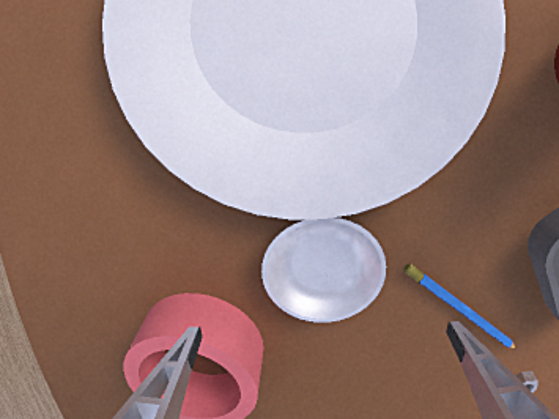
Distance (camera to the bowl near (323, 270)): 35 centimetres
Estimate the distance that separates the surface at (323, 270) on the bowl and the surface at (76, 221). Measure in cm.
25.3 centimetres
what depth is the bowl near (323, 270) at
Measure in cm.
35 centimetres
